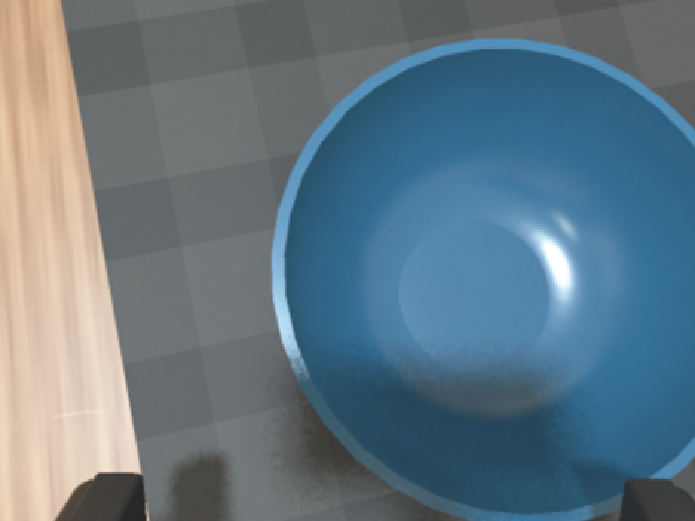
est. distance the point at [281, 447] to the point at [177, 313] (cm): 5.2
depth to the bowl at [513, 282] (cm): 22.7
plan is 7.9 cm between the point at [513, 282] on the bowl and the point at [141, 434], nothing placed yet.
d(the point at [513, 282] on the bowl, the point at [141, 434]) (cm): 12.3
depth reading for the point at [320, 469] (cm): 21.6
